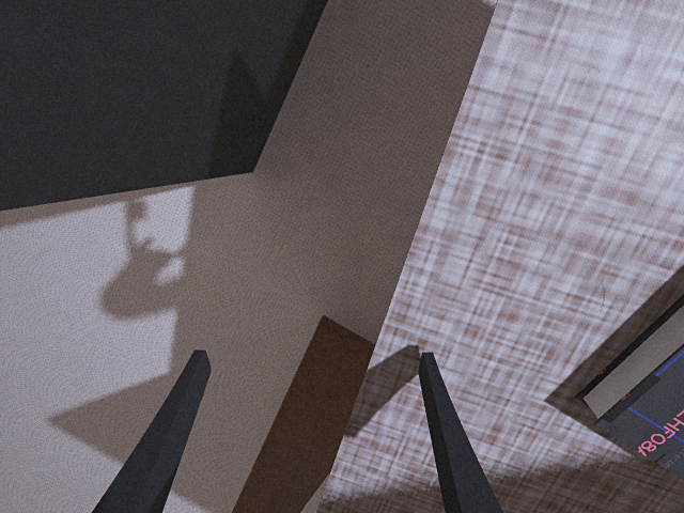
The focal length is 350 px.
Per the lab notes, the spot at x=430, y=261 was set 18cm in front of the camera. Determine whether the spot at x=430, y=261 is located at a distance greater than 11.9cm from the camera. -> Yes.
